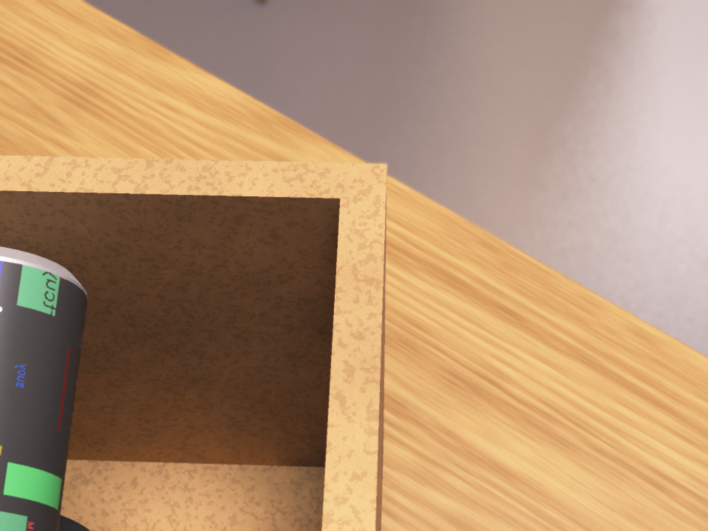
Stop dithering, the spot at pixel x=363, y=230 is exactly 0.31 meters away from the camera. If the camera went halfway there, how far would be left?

0.155 meters.

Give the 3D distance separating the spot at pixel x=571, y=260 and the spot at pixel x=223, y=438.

0.739 meters.

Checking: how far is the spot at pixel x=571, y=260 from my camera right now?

1.119 meters.

